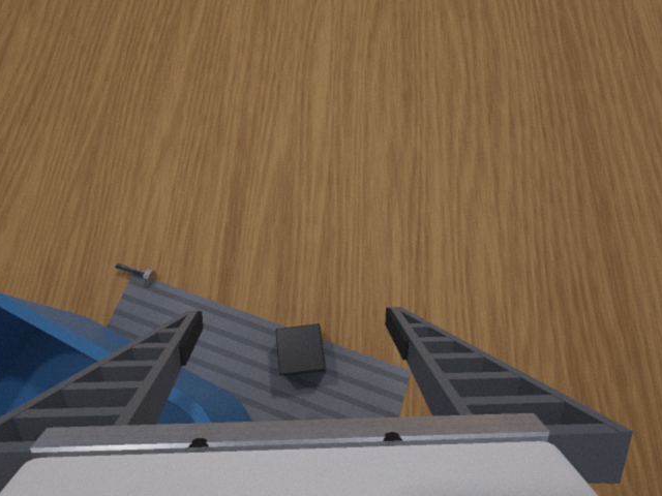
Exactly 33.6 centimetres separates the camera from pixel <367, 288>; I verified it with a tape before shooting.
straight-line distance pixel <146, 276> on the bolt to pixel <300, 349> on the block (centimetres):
14.9
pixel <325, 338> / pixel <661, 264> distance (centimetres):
28
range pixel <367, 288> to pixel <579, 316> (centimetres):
16.7
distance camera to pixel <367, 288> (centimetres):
33.6
